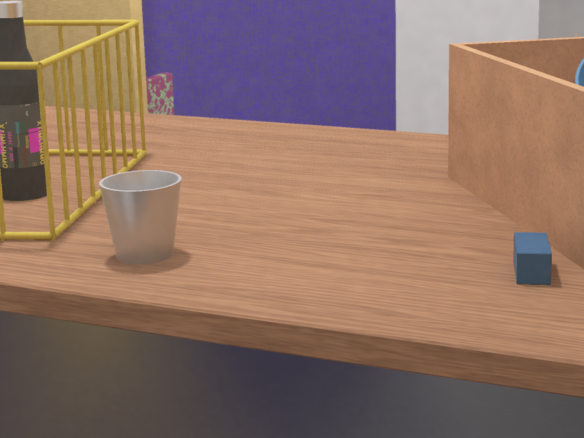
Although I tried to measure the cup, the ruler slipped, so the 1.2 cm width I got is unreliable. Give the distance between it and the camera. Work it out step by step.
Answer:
Real span ≈ 6.6 cm
Edge pixels: (107, 217), (177, 217)
Span in pixels = 177 - 107 = 70 px
Focal length ≈ 1050 px
Depth = focal length * real span / span in pixels = 1050 * 6.6 / 70 = 99.0 cm
